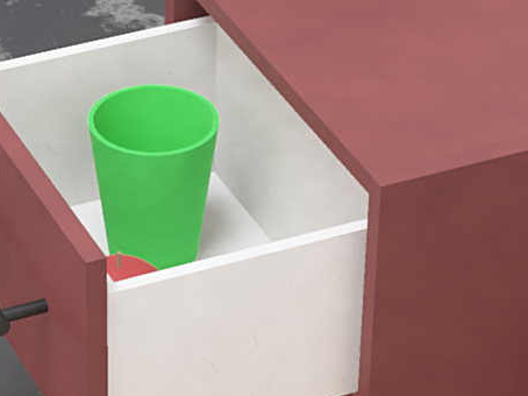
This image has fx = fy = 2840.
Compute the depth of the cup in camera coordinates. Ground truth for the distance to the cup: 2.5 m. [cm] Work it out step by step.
Distance ~ 250.0 cm (your figure)
So the depth is 250.0 cm.
